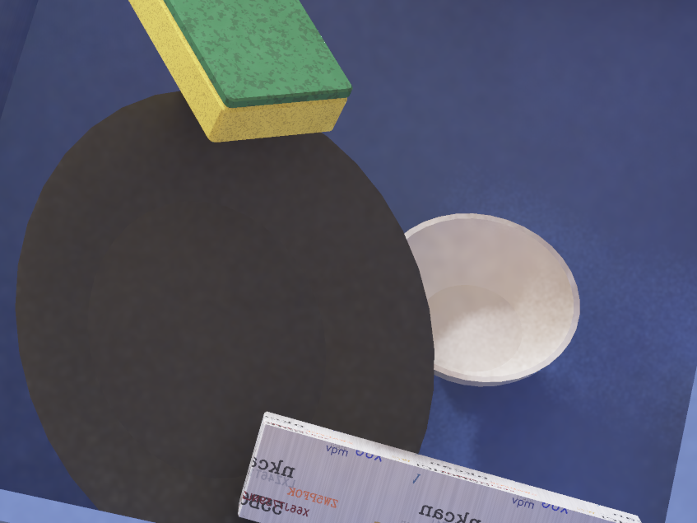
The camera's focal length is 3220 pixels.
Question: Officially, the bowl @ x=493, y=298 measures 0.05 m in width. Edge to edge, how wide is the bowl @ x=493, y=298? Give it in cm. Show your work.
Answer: Physical size ~ 5.0 cm (given)
Answer: 5.0 cm
